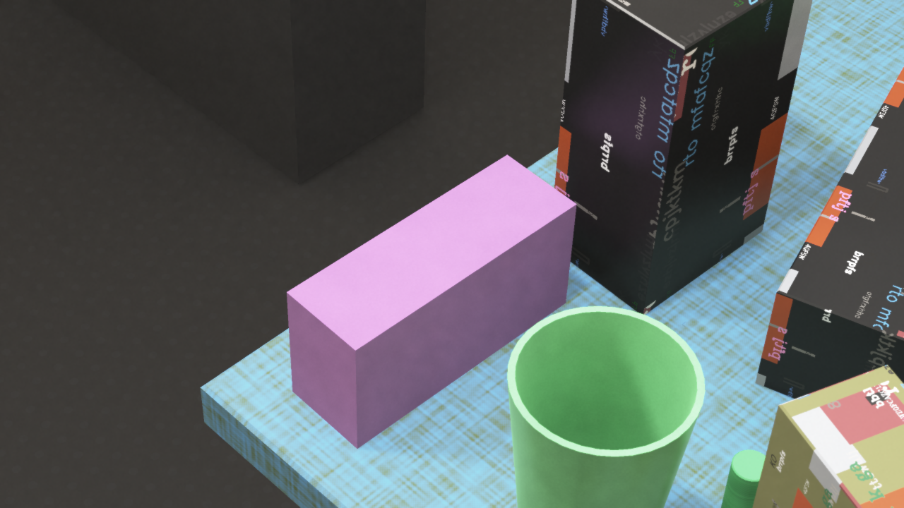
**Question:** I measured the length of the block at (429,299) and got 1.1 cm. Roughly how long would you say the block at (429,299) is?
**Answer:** Roughly 15.7 cm. The 1.1 cm figure must have the wrong number or unit.

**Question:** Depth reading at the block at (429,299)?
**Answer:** It's about 76 cm away.

